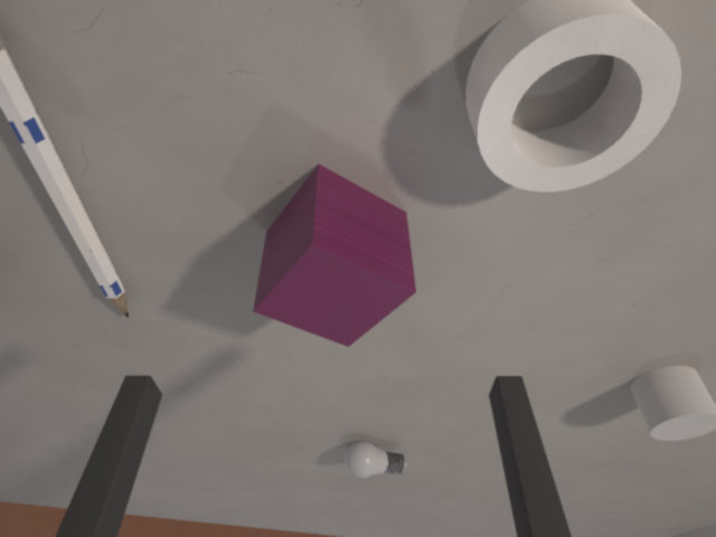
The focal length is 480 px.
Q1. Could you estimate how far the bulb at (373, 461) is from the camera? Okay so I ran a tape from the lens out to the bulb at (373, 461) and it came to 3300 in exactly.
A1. I think there's been a mix-up: it looks like 12.1 in, not 3300 in.

